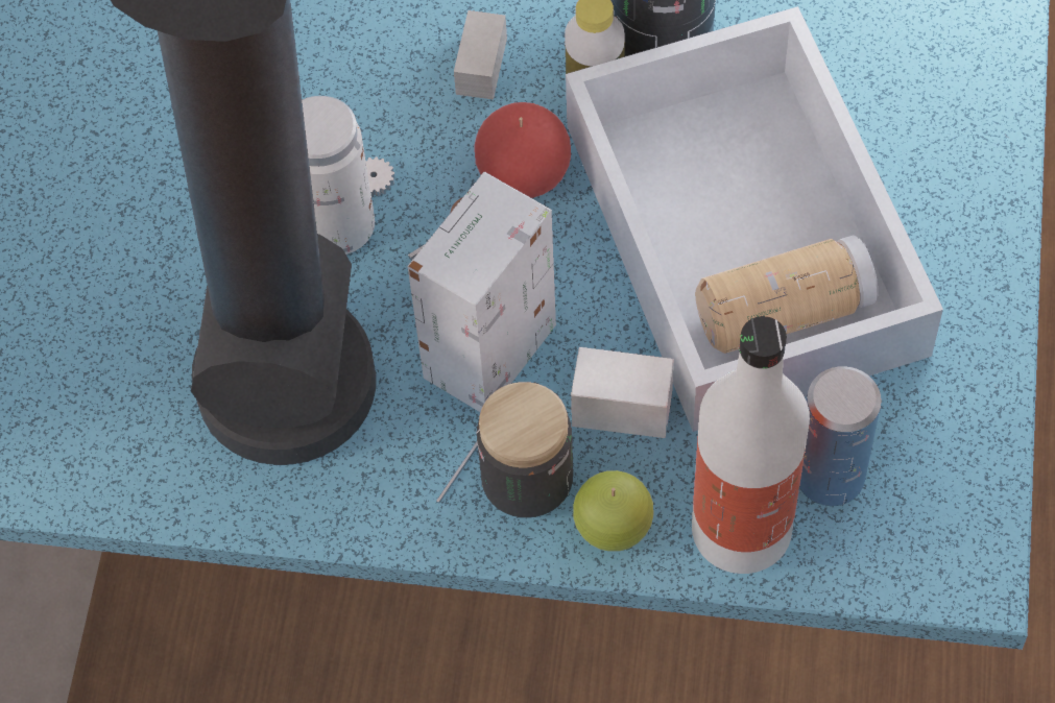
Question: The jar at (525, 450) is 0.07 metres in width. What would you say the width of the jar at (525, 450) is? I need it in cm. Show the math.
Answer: True span ~ 7.0 cm (from the question)
So the width is 7.0 cm.
